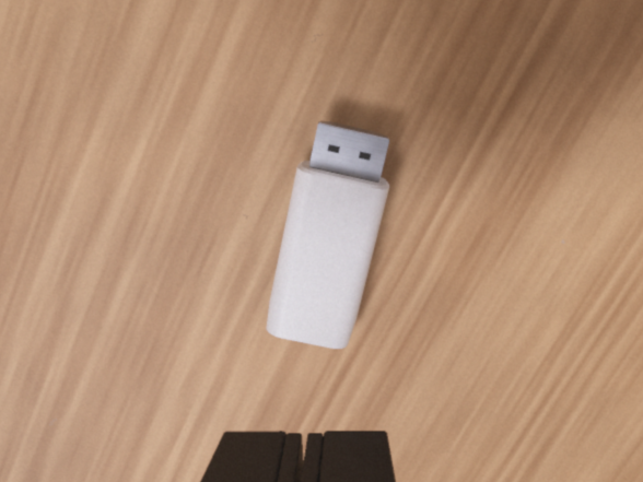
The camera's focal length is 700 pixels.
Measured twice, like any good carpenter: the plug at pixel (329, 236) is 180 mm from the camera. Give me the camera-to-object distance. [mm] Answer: 180
